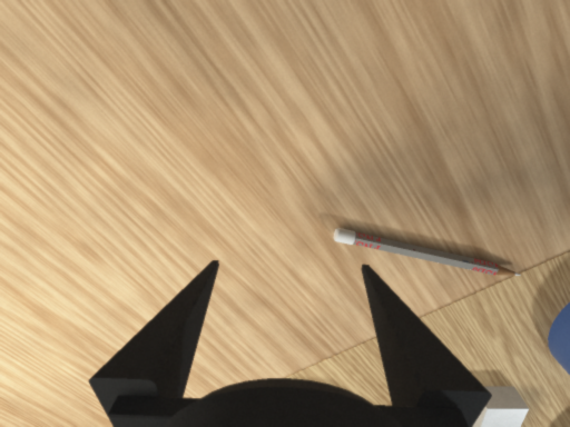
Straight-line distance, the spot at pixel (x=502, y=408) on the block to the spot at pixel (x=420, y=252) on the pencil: 172 mm.
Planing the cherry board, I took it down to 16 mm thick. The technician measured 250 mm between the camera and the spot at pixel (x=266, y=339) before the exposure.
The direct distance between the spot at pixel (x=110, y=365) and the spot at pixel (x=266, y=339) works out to 179 mm.
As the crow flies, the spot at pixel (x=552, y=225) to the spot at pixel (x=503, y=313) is 77 mm.
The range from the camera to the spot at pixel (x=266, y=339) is 250 mm.
